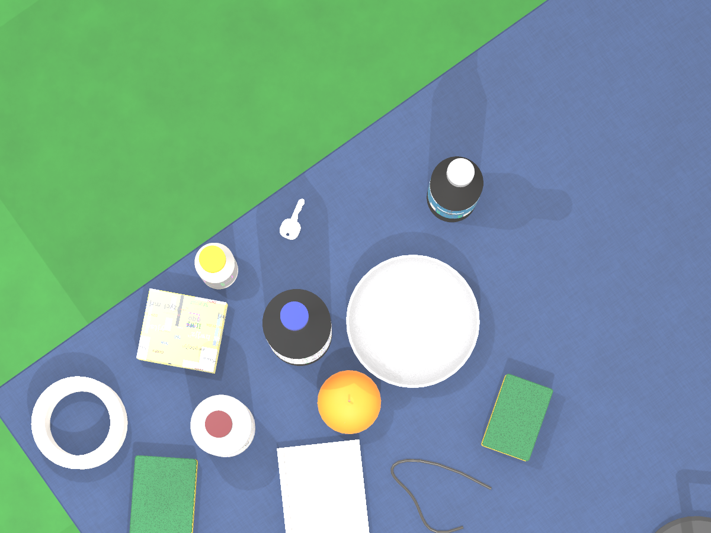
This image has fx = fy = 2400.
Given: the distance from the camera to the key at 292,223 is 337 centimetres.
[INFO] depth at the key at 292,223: 337 centimetres
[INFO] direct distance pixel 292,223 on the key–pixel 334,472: 35 centimetres
